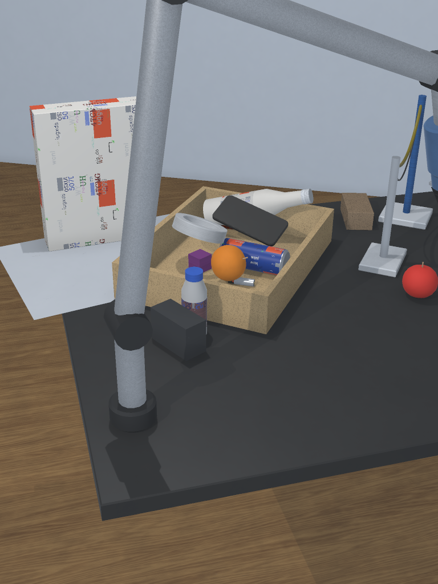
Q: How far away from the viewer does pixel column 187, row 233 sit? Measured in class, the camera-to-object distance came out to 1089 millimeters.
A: 1089 millimeters
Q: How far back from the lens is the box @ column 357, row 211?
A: around 1257 millimeters
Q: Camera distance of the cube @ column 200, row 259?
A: around 1117 millimeters
